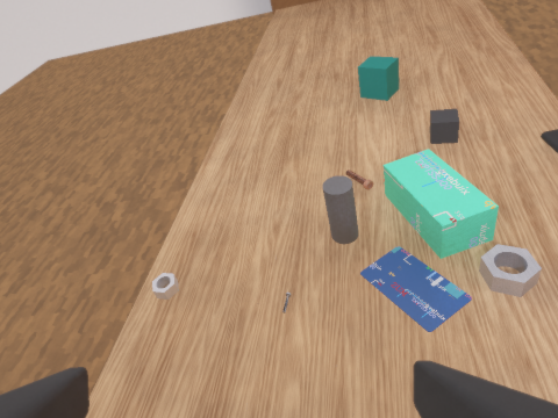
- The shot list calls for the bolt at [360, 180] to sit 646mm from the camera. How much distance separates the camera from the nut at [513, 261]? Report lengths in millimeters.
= 381
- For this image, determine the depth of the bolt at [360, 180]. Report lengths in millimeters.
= 507
